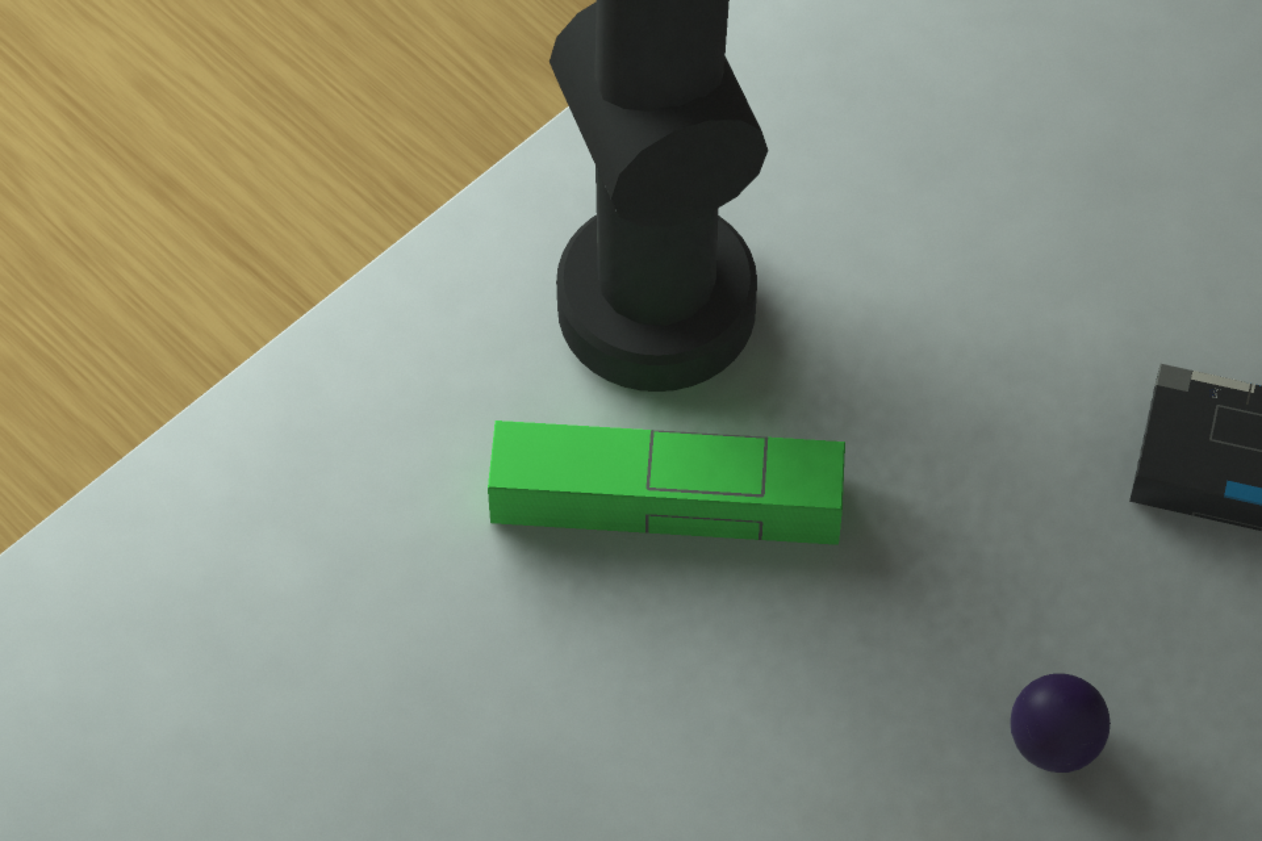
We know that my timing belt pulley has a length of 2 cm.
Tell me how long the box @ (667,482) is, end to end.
18 cm
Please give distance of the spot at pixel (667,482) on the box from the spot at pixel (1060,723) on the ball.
24 cm
